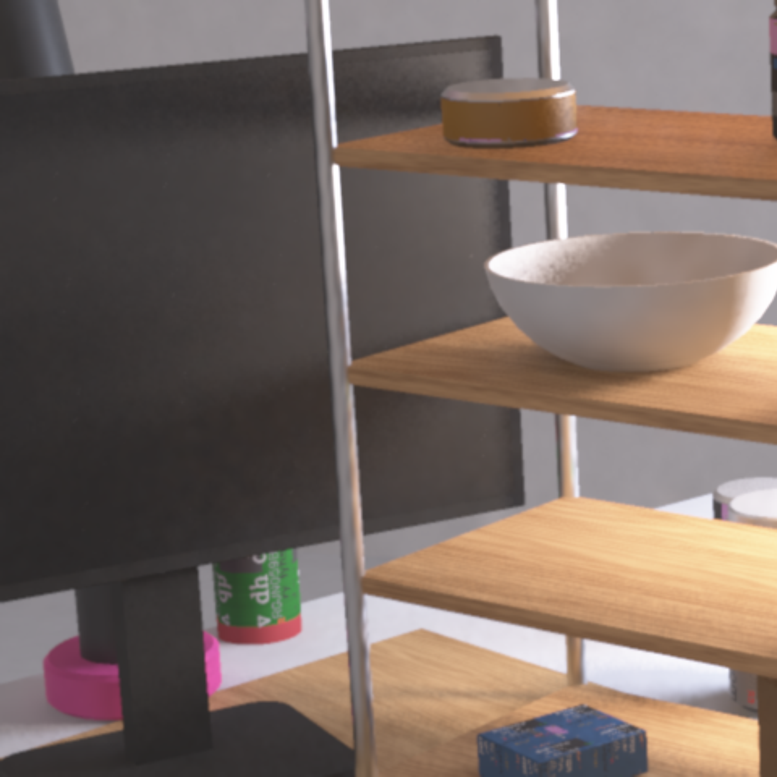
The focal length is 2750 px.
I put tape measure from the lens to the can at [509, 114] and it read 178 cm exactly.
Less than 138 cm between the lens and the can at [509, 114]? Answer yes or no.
no
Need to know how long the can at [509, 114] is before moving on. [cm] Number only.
9
